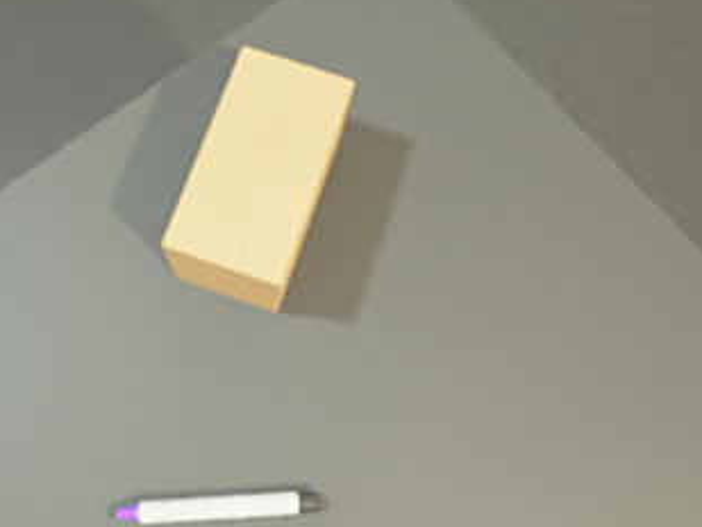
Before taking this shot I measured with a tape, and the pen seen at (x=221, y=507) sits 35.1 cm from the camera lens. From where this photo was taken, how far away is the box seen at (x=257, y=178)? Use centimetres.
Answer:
About 35 cm
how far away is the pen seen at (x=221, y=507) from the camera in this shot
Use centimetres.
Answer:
35.1 cm
